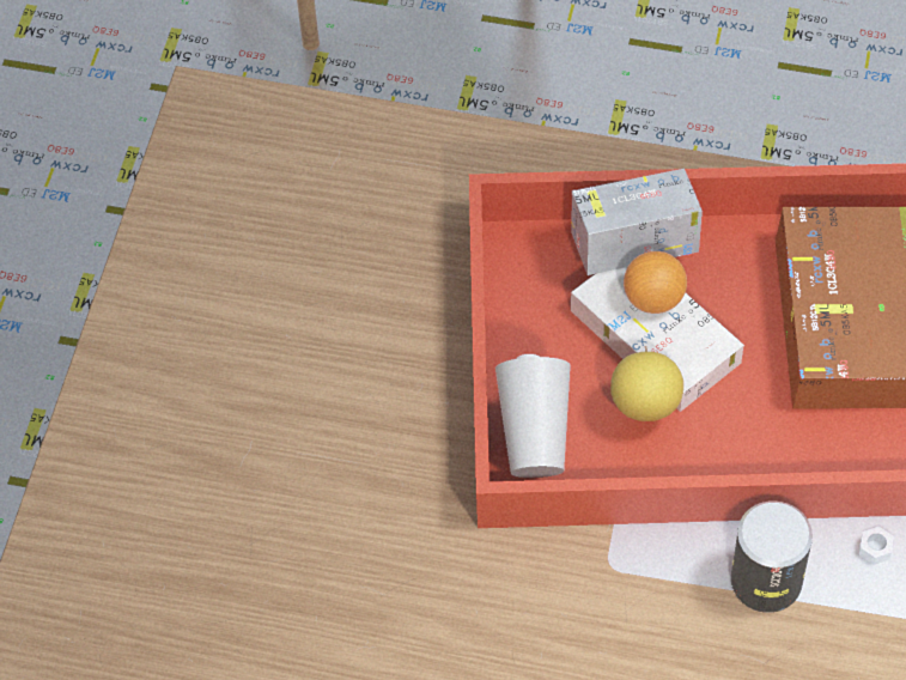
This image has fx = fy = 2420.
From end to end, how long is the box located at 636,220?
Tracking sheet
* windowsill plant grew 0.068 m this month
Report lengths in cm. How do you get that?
Depth ≈ 260.7 cm
Endpoints: (572, 234), (701, 208)
Apparent size = √((701 − 572)² + (234 − 208)²) = 132 px
True size = depth × apparent size / focal length = 260.7 × 132 / 2420 = 14.2 cm
